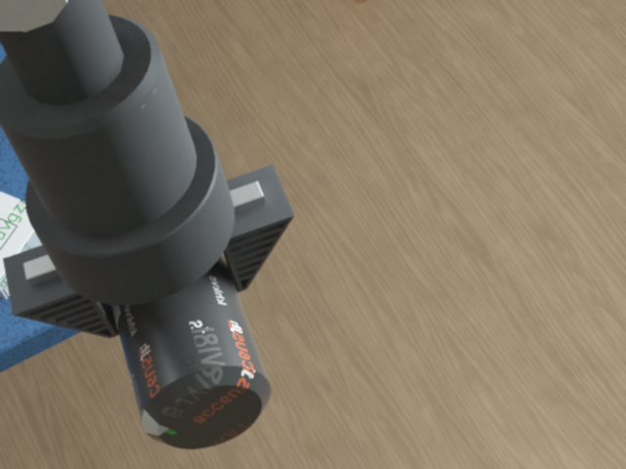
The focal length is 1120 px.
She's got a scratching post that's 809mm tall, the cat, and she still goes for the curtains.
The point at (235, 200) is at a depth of 508mm.
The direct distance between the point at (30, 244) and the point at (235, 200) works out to 407mm.
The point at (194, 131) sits 488mm from the camera.
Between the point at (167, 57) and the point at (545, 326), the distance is 809mm.
